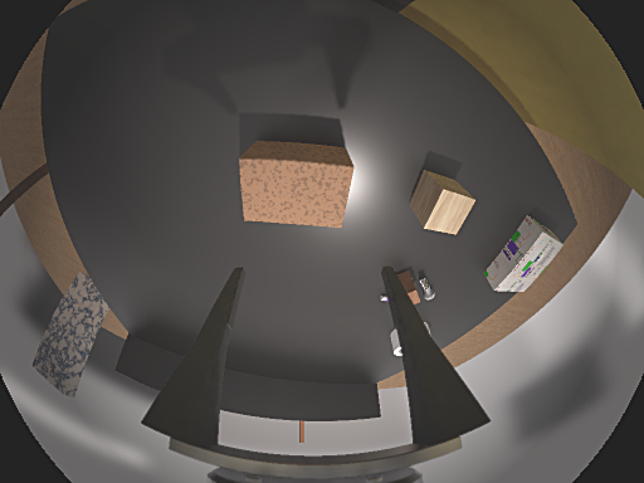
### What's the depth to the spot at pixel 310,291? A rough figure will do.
In camera coordinates, the spot at pixel 310,291 has a depth of 35 cm.

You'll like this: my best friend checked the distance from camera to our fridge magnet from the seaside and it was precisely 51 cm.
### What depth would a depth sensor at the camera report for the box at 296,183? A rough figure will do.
The range from the camera to the box at 296,183 is 17 cm.

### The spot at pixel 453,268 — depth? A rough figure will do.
Measured from the camera, the spot at pixel 453,268 is 33 cm away.

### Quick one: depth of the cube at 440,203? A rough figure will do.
The z-distance from the camera to the cube at 440,203 is 19 cm.

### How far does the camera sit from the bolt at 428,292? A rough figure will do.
Measured from the camera, the bolt at 428,292 is 34 cm away.

